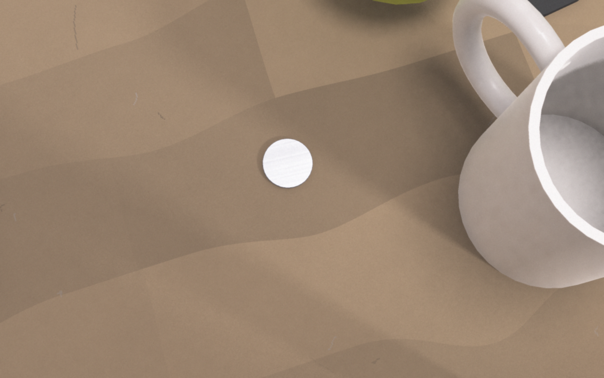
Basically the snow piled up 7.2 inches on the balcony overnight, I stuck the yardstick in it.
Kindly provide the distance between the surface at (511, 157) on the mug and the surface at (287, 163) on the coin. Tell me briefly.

Roughly 4 inches.

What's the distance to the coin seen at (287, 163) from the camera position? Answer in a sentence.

That's 15.5 inches.

